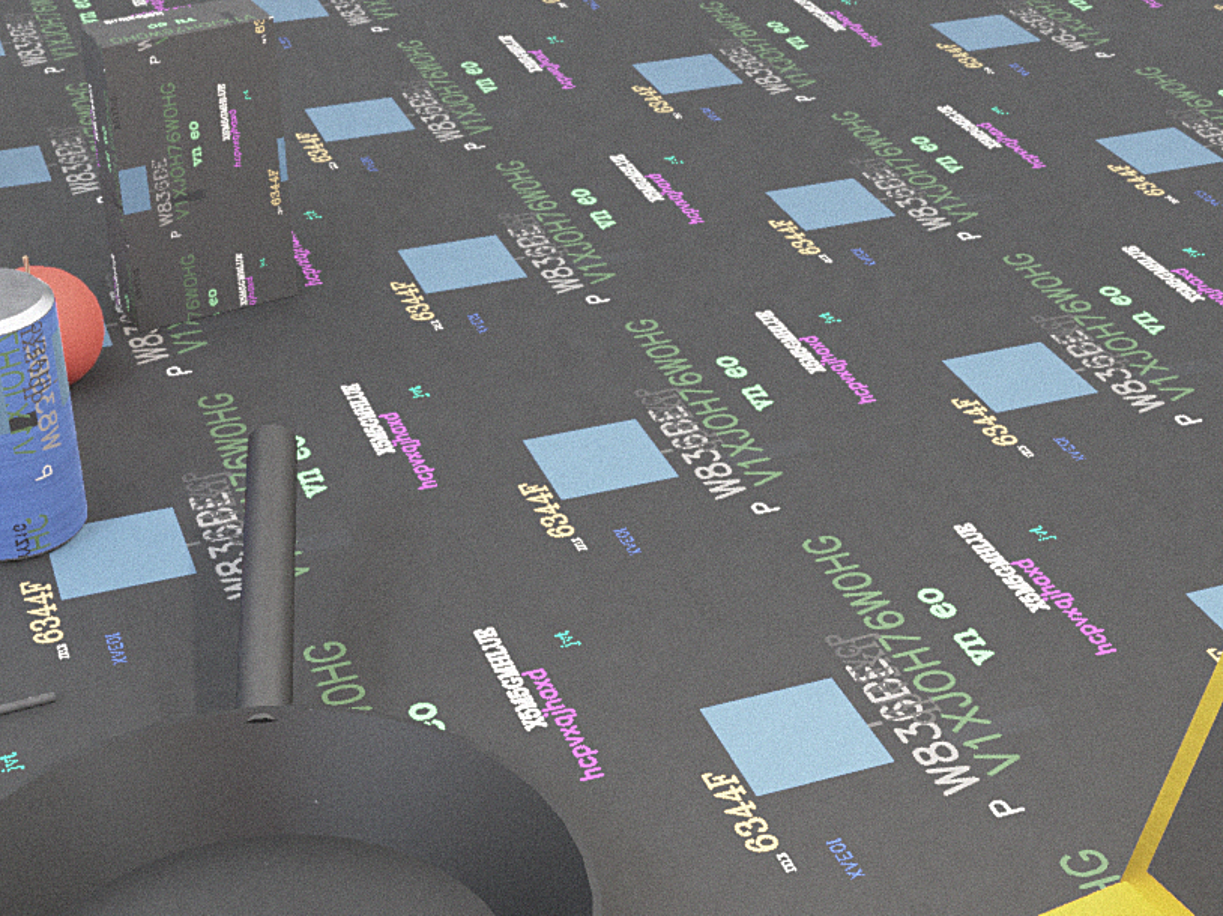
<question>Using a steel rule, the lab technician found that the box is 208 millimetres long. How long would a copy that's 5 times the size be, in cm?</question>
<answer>Going by the figure you gave, it's 104 centimetres.</answer>
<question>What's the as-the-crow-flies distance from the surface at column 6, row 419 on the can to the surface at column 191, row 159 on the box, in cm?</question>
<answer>Straight line: 30.7 centimetres.</answer>
